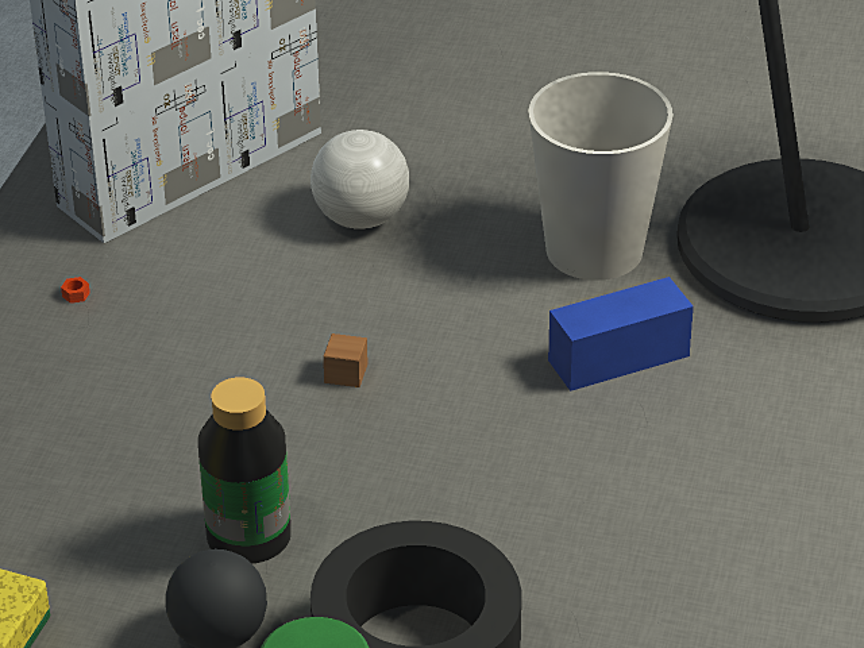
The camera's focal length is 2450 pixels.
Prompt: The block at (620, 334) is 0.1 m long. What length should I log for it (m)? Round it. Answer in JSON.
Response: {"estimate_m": 0.1}

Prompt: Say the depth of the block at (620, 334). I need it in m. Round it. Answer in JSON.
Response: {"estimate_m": 1.6}

